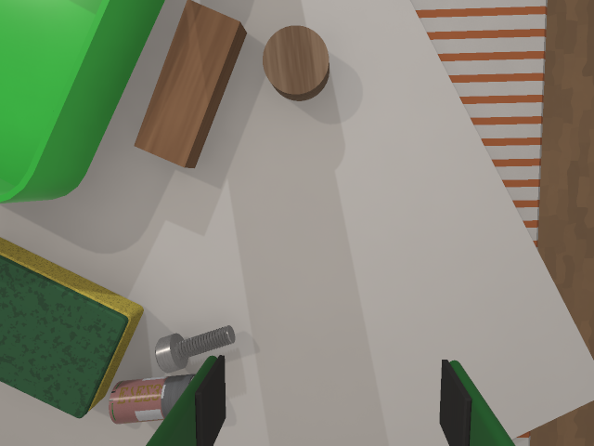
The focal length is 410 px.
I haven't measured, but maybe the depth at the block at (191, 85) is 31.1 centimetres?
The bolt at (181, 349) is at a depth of 26.4 centimetres.
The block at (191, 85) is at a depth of 24.3 centimetres.
